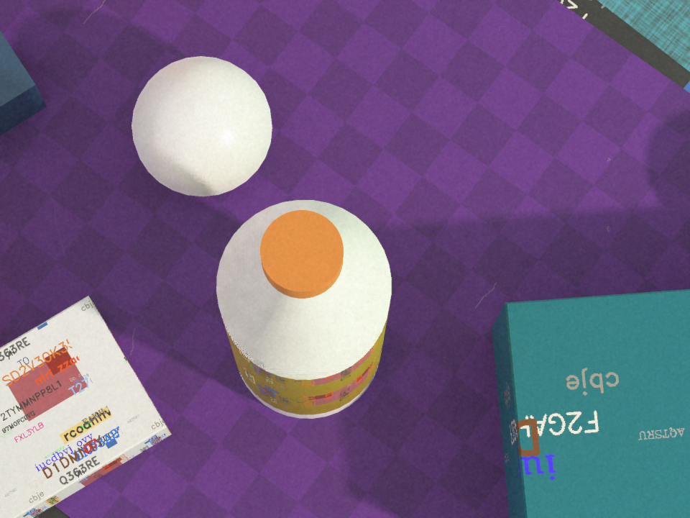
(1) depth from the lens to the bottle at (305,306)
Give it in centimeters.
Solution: ~71 cm.
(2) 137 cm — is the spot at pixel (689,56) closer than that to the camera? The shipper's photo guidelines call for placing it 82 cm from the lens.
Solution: No.
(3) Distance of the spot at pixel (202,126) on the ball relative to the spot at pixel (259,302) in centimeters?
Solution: ~15 cm.
